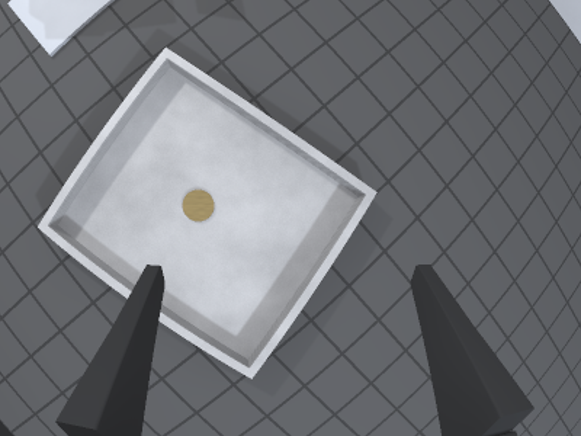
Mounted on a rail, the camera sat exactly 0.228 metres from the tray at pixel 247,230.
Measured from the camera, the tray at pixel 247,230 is 0.228 metres away.
